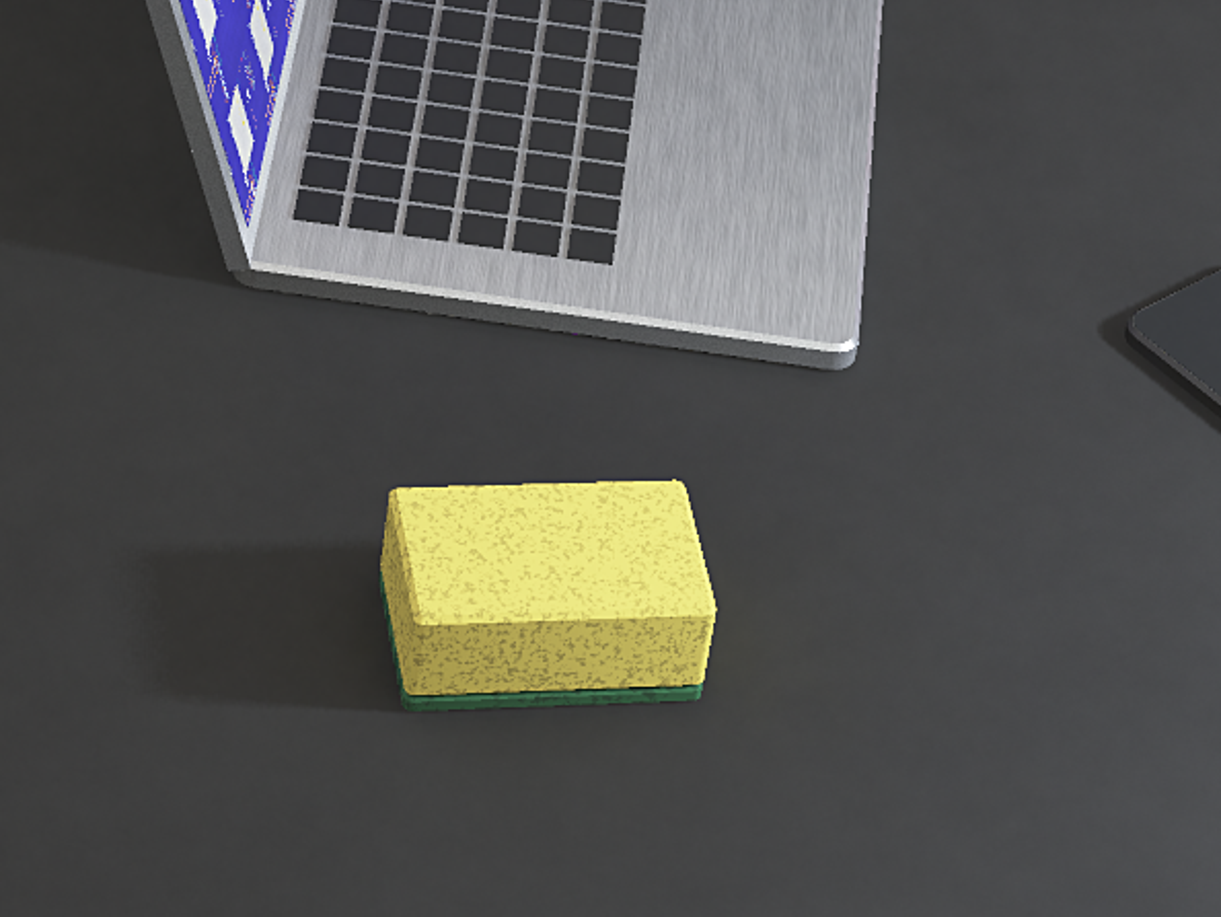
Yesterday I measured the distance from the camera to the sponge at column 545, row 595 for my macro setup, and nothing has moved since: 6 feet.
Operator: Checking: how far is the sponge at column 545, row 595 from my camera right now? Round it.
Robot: The depth is 6 feet.
